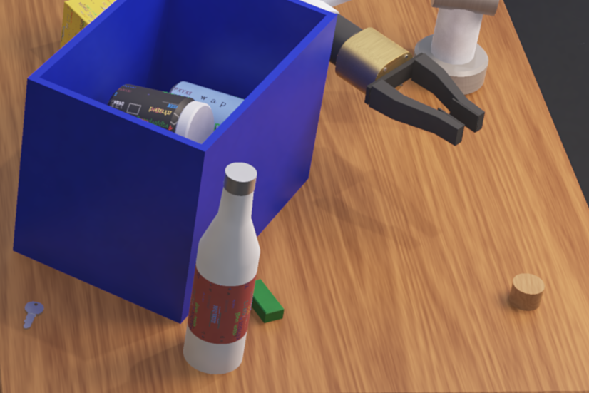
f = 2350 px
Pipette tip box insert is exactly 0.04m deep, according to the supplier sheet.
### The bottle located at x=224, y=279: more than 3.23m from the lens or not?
no

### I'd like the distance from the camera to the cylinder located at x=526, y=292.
The cylinder located at x=526, y=292 sits about 2.47m away.

